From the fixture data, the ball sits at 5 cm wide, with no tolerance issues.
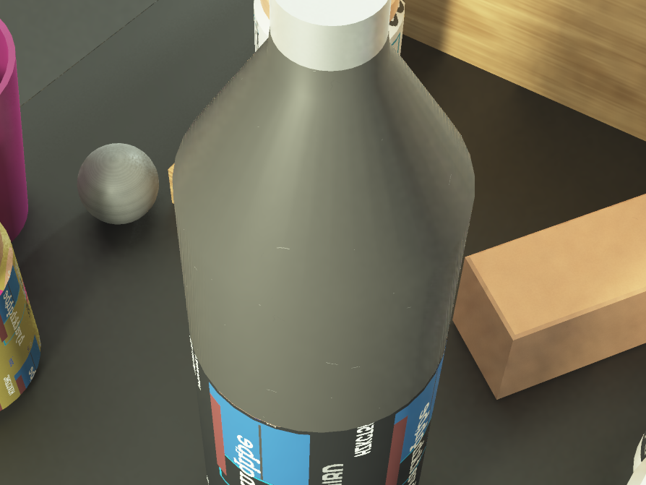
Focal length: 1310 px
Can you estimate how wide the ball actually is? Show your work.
Real size ≈ 5.0 cm (given)
So the width is 5.0 cm.
